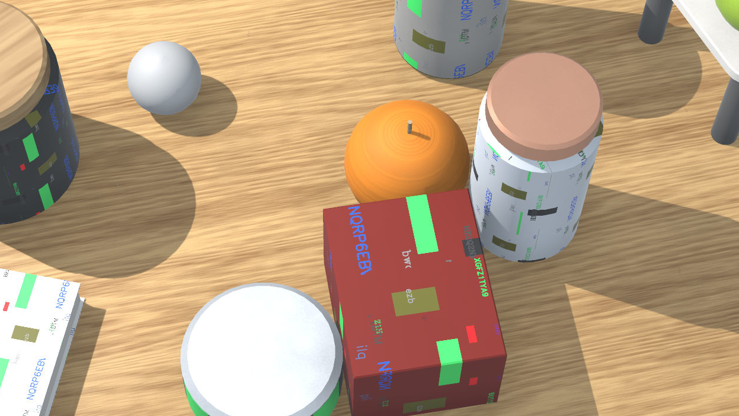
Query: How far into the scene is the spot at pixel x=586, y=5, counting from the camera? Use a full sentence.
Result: The distance from the camera to the spot at pixel x=586, y=5 is 101.5 centimeters.
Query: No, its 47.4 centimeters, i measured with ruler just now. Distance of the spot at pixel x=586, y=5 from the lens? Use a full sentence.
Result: Measured from the camera, the spot at pixel x=586, y=5 is 47.4 centimeters away.
